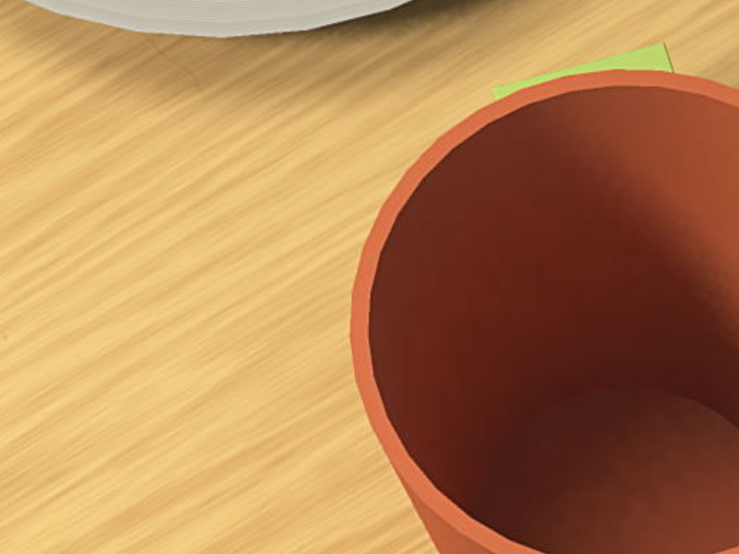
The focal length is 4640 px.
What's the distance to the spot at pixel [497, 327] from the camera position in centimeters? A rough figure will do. Approx. 82 cm.
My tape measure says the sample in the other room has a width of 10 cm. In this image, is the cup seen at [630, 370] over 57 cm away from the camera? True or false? True.
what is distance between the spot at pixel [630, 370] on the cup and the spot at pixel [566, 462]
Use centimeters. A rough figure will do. Approx. 2 cm.
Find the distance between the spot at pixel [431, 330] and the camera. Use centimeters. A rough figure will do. Approx. 80 cm.
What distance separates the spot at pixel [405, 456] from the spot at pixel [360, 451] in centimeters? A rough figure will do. Approx. 11 cm.
